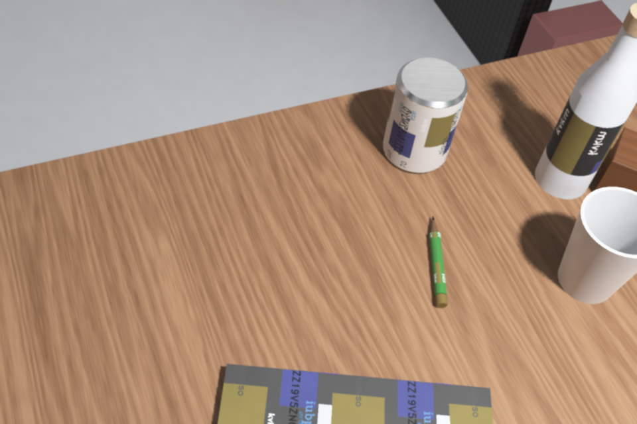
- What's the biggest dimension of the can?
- 12.5 centimetres
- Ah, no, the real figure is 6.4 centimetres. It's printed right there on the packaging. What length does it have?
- 6.4 centimetres
